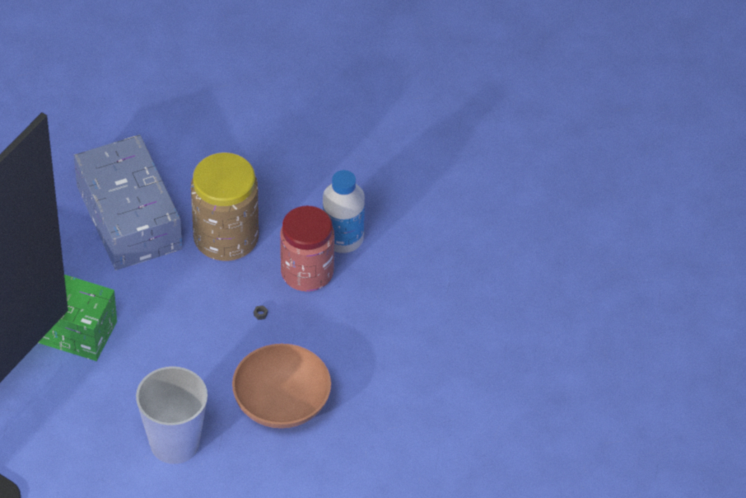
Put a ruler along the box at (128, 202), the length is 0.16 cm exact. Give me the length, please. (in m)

I think there's been a mix-up: it looks like 0.16 m, not 0.16 cm.

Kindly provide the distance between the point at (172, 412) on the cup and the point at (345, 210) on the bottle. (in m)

0.35 m

